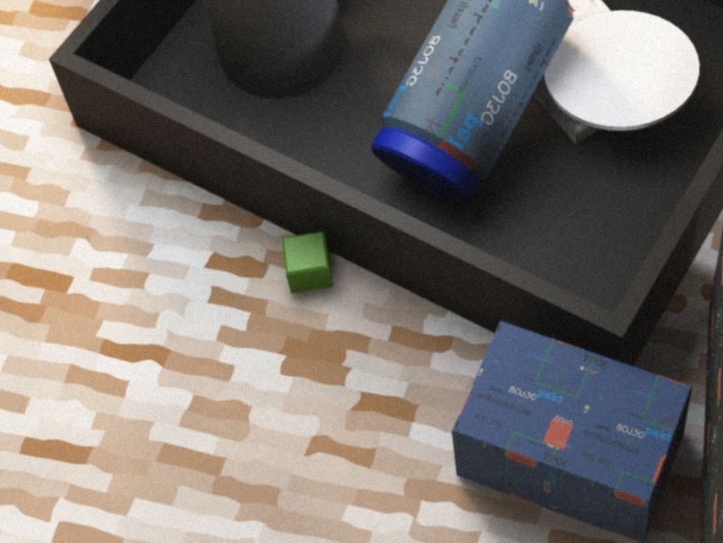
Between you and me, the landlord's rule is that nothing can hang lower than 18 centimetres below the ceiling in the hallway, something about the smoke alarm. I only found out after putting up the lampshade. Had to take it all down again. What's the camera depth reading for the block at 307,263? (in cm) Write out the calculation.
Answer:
Real size ~ 2.6 cm
Edges: (285, 266), (328, 259)
Size in the image = sqrt((328 - 285)**2 + (266 - 259)**2) = 44 px
Focal length ~ 1690 px
Distance = focal length * real size / size in the image = 1690 * 2.6 / 44 = 99.9 cm
